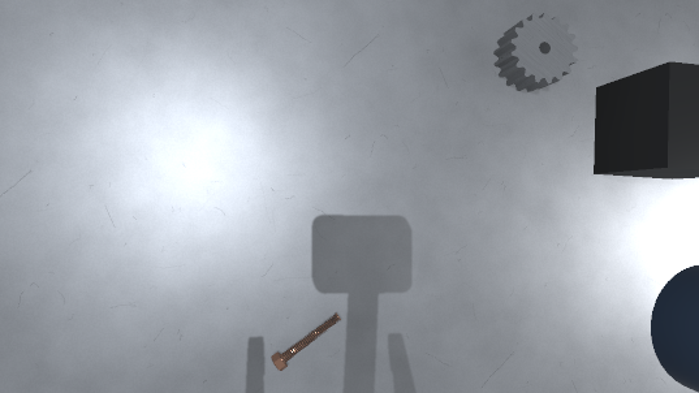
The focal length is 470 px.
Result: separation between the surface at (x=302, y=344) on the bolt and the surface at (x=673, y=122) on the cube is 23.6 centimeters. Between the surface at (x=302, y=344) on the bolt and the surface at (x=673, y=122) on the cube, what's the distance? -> It comes to 23.6 centimeters.
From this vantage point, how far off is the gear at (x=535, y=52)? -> That's 28.1 centimeters.
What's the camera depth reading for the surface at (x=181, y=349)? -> Depth: 26.6 centimeters.
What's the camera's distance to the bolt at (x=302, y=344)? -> Depth: 27.1 centimeters.
